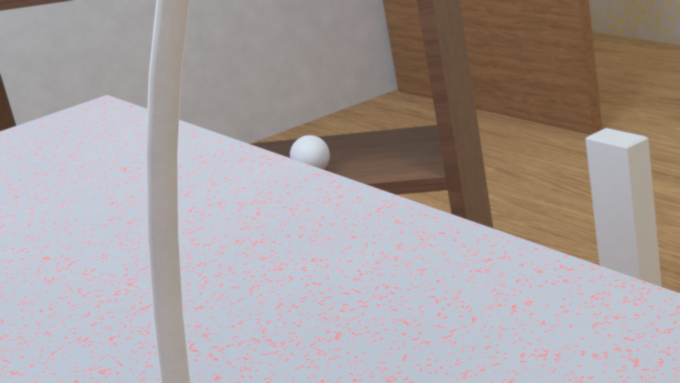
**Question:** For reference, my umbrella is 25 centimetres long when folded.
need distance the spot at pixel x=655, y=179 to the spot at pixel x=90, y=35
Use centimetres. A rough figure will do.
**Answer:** Around 154 centimetres.

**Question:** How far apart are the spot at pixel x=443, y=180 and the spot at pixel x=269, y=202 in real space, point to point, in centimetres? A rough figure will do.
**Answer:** approx 60 centimetres

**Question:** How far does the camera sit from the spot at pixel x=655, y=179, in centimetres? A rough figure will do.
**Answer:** Roughly 268 centimetres from the viewpoint.

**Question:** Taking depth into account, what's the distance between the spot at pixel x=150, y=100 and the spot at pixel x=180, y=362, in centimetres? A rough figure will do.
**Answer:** Roughly 7 centimetres in a straight line.

